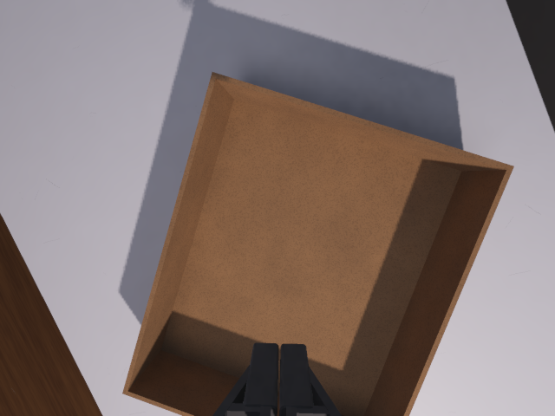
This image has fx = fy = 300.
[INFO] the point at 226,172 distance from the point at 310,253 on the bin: 11.3 cm
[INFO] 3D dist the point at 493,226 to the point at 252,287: 23.6 cm
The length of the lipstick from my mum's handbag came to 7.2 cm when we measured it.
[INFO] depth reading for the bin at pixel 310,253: 29.8 cm
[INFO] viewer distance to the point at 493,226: 28.4 cm
